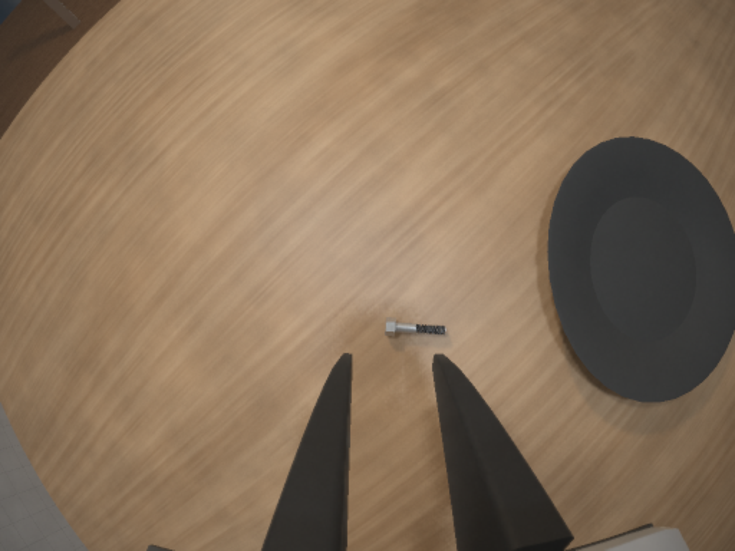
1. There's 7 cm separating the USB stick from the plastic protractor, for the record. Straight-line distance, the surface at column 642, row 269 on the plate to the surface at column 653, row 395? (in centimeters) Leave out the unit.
8.4
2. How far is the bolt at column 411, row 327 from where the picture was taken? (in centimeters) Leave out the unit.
21.1
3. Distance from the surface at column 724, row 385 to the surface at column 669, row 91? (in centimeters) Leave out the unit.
25
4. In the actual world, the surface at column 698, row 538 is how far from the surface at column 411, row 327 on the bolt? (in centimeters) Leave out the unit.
32.8
